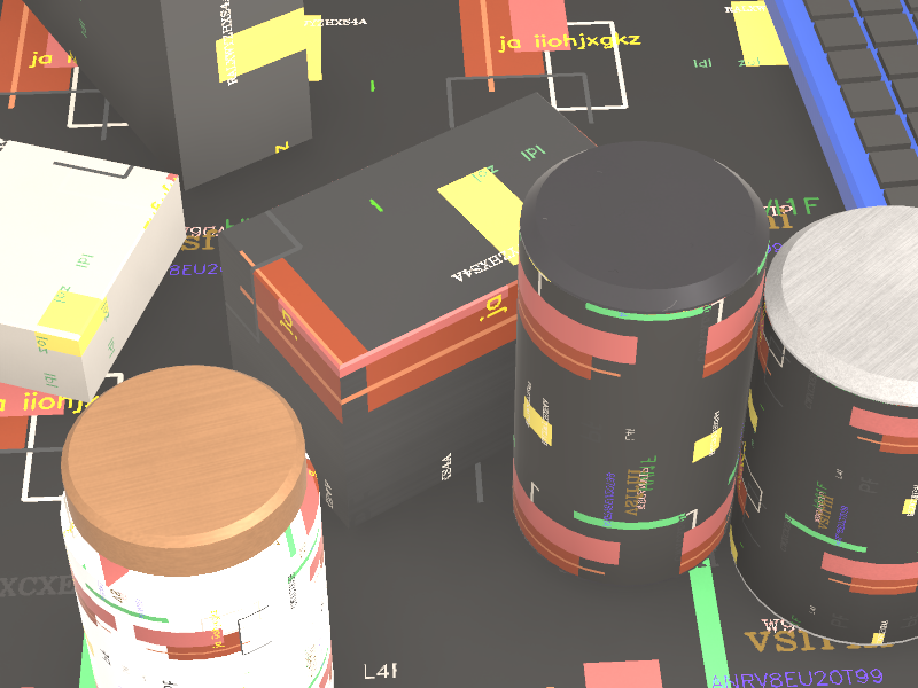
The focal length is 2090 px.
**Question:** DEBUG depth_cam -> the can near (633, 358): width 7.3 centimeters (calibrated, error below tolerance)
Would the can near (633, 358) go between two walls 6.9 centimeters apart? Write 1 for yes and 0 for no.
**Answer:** 0

